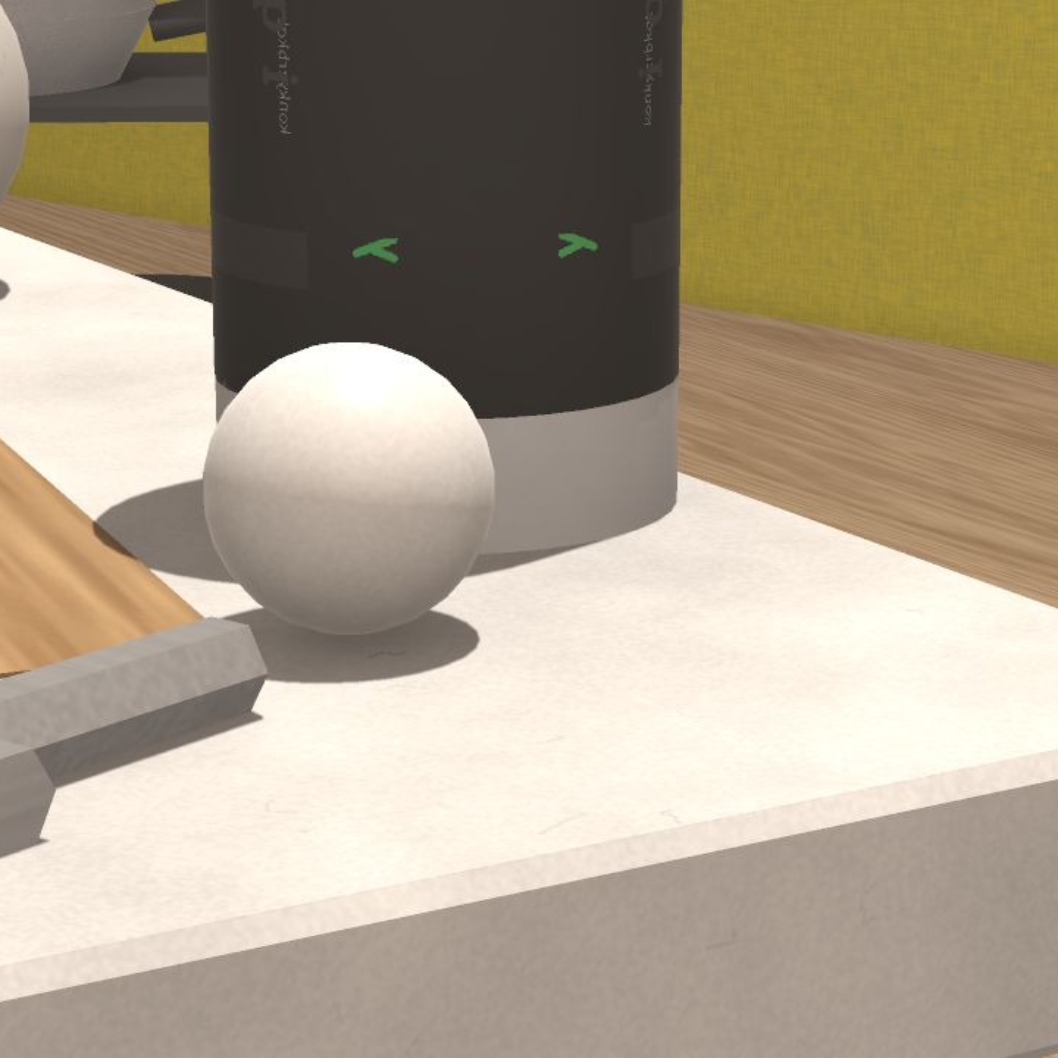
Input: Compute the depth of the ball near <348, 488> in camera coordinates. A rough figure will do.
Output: 0.33m
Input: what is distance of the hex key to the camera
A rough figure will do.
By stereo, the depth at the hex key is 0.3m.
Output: 0.3m
